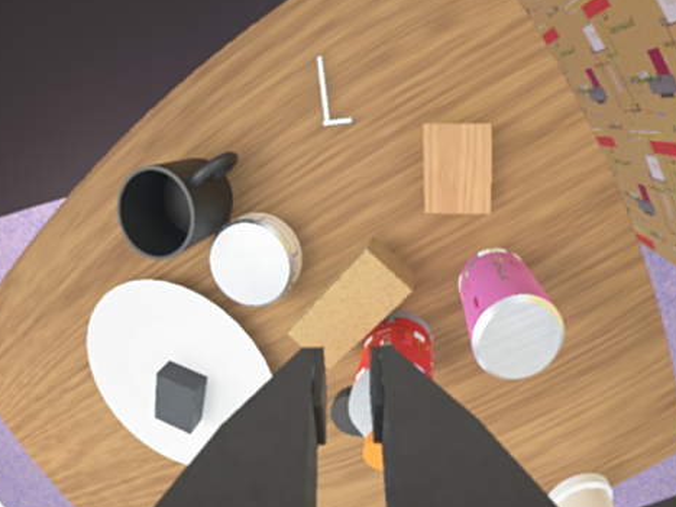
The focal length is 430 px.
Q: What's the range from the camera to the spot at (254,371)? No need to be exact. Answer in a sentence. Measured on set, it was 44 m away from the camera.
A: I think there's been a mix-up: it looks like 44cm, not 44 m.
